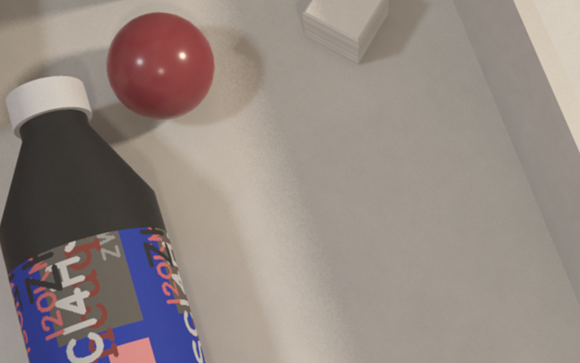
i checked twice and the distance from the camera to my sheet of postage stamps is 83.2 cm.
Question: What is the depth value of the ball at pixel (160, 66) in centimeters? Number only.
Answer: 33.9

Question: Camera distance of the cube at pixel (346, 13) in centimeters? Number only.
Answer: 35.5

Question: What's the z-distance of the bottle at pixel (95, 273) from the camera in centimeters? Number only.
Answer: 30.4

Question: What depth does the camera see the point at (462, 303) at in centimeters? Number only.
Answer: 35.1

